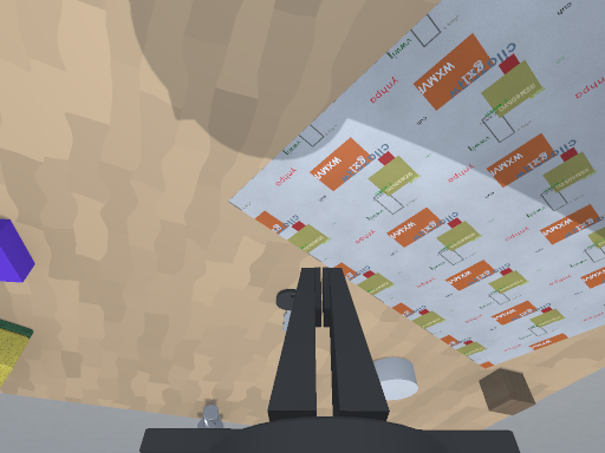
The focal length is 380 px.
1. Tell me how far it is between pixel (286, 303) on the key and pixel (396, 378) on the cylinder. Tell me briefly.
About 5.1 in.
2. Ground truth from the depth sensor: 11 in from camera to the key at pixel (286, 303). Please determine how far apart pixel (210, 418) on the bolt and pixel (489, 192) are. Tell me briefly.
I get 13.4 in.
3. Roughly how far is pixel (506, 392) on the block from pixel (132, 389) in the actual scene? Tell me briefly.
Straight line: 14.1 in.
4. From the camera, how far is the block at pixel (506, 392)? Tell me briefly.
13.5 in.
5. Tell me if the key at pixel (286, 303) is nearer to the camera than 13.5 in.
Yes.
